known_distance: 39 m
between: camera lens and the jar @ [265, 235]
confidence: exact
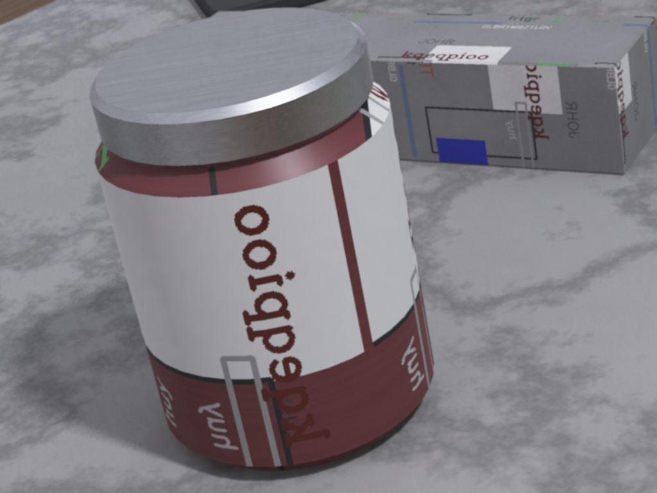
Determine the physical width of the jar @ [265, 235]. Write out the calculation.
39 m can't be right, so I'll go by the picture.
Depth ~ 38.8 cm
Edges: (127, 279), (406, 201)
Size in the image = sqrt((406 - 127)**2 + (279 - 201)**2) = 290 px
Focal length ~ 1480 px
Actual size = depth * size in the image / focal length = 38.8 * 290 / 1480 = 7.6 cm
